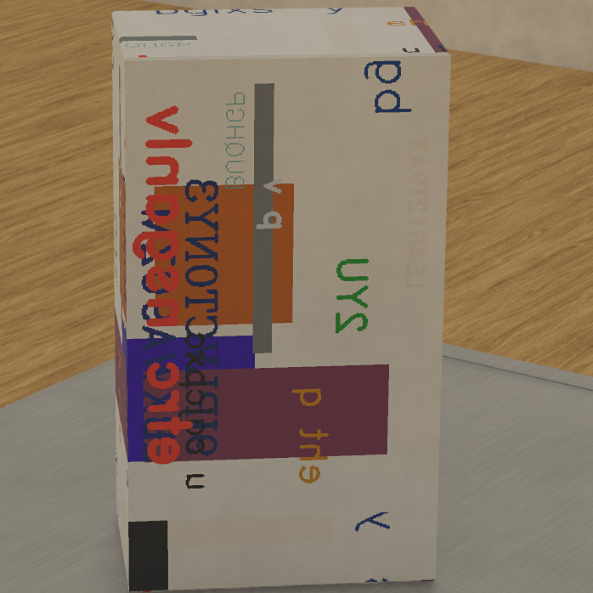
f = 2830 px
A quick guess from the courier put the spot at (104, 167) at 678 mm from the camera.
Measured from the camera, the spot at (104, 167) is 3646 mm away.
